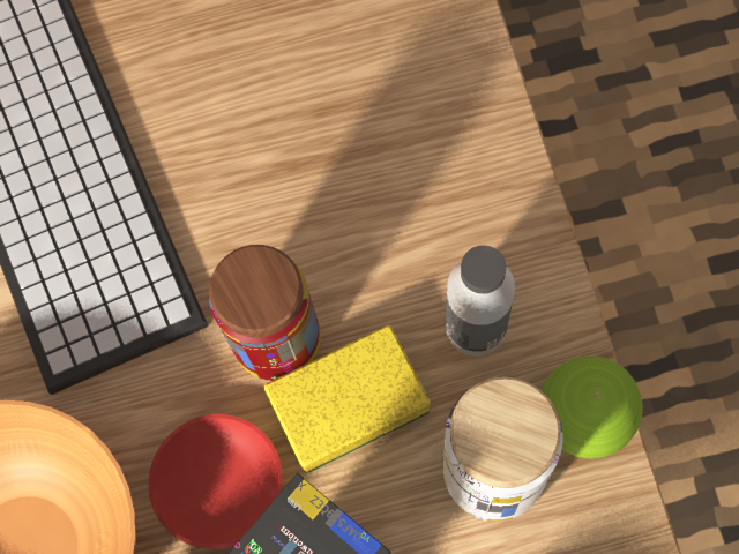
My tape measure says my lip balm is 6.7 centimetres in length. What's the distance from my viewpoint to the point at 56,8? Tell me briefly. 108.8 centimetres, roughly.
